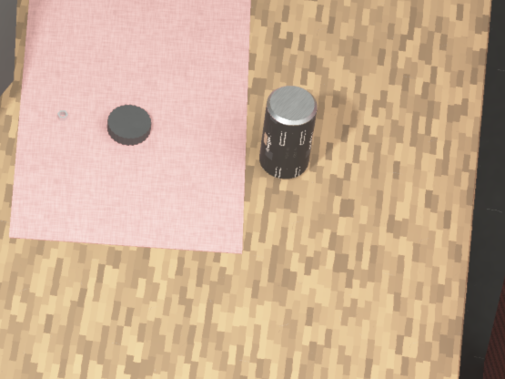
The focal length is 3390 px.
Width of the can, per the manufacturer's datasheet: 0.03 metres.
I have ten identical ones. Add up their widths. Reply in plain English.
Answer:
That would be 0.3 metres.
